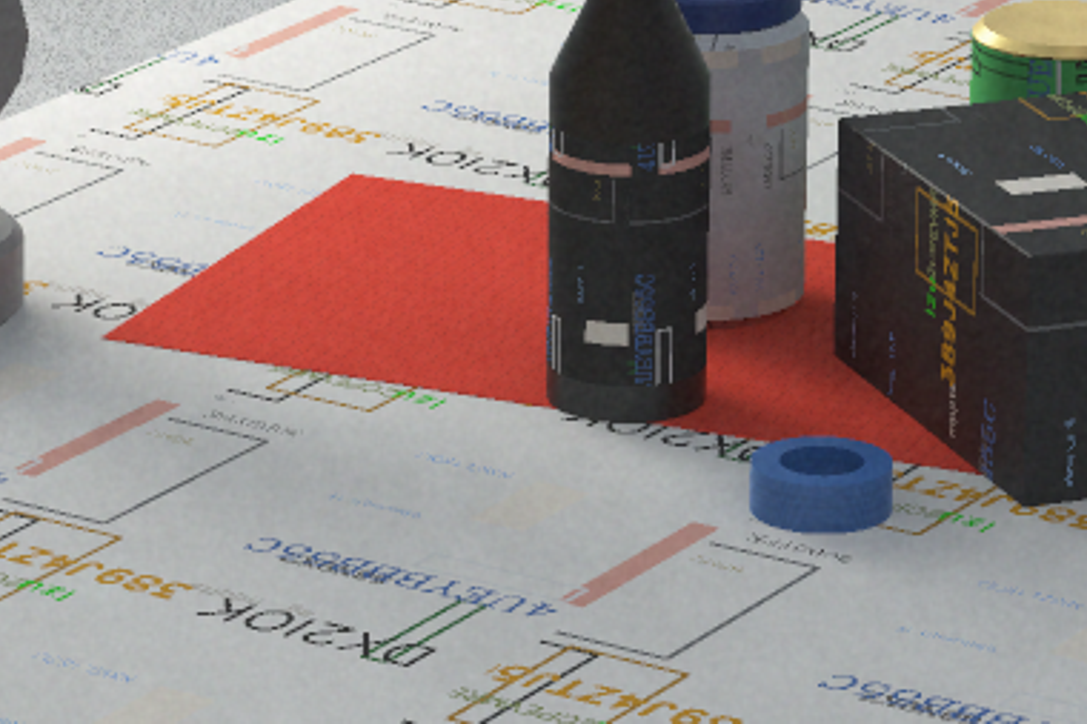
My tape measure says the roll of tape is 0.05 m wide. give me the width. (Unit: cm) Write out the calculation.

True span = 5.0 cm (given)
There's nothing to calculate: the width is 5.0 cm.
